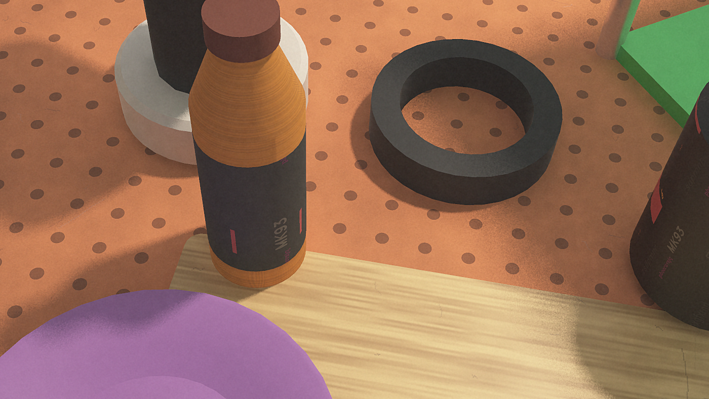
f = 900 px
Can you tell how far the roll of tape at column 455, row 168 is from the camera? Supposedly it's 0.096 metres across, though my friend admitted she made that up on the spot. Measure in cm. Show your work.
True size ≈ 10.5 cm
Opposite edges: (370, 111), (559, 132)
Size in the image = √((559 - 370)² + (132 - 111)²) = 190 px
Depth = focal length · true size / size in the image = 900 · 10.5 / 190 = 49.7 cm
